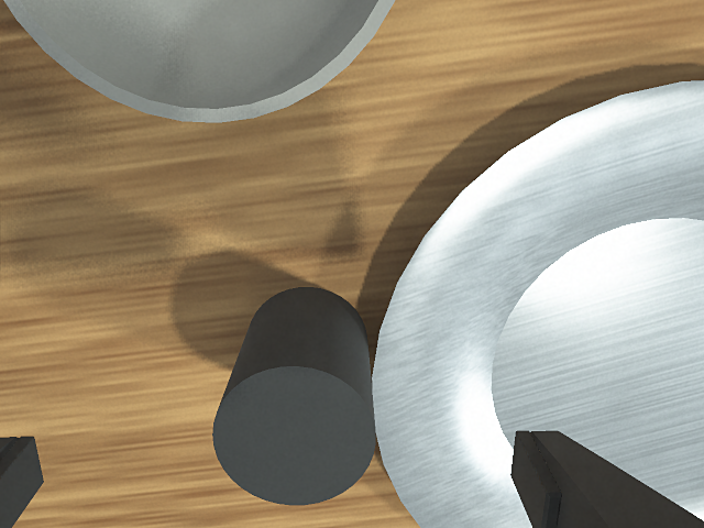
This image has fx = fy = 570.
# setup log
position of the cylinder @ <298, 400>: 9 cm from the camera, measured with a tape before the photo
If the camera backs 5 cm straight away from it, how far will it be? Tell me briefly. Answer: That comes to 14 cm.
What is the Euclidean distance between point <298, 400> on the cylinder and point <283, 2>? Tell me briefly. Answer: It comes to 6.9 cm.
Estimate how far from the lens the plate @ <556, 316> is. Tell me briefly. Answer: 12.1 cm.
